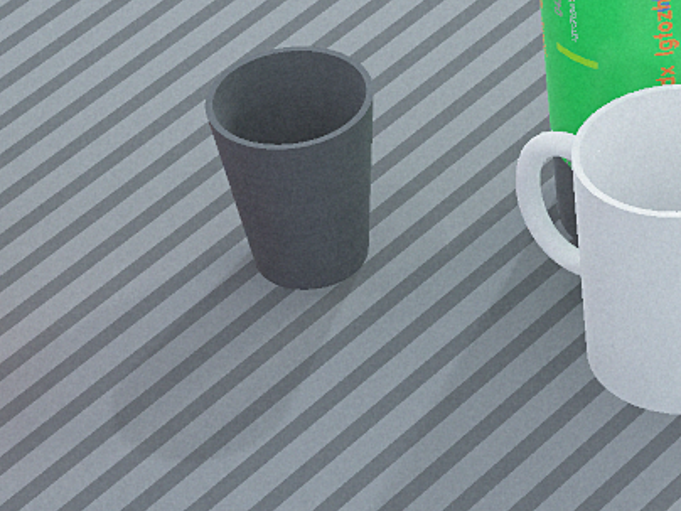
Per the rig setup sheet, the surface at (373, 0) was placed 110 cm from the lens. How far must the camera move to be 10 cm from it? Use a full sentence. That comes to 100 cm.
